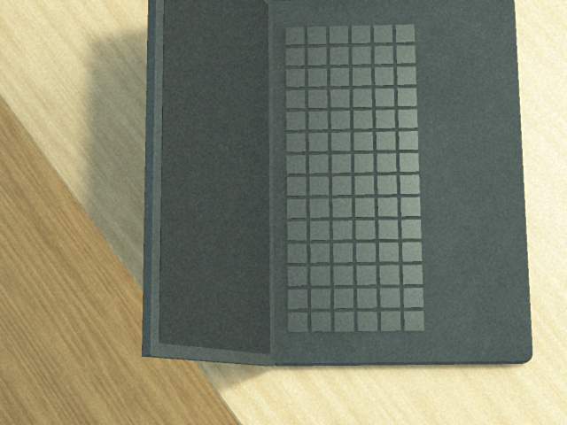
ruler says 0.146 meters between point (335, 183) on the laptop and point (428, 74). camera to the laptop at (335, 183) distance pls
1.022 meters
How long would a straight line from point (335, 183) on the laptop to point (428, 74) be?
0.146 meters
